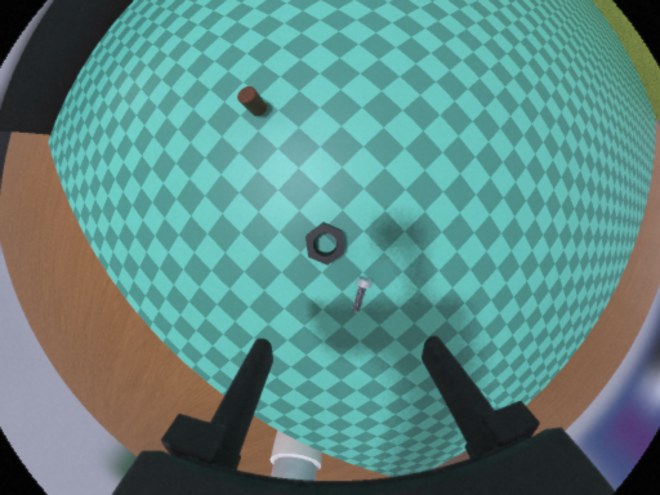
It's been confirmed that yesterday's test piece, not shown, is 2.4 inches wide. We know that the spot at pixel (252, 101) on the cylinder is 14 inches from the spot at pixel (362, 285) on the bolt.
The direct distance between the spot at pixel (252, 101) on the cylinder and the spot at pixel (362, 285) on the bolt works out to 14 inches.
